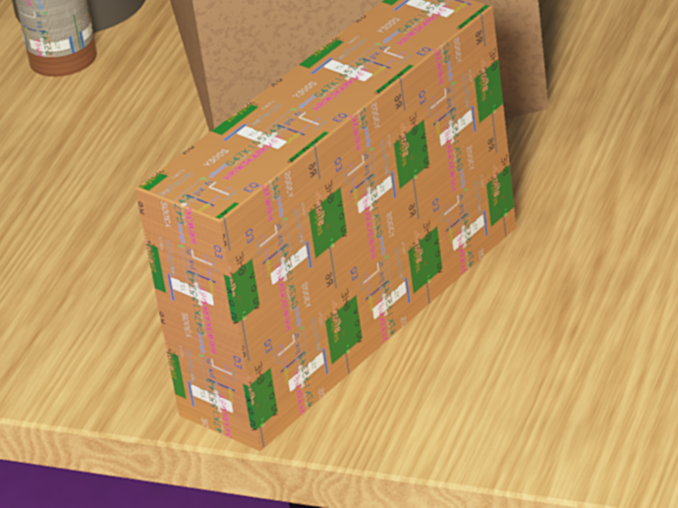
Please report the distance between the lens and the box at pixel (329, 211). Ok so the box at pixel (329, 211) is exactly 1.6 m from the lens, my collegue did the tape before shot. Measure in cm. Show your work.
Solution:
Depth ~ 160.0 cm (given)
So the depth is 160.0 cm.
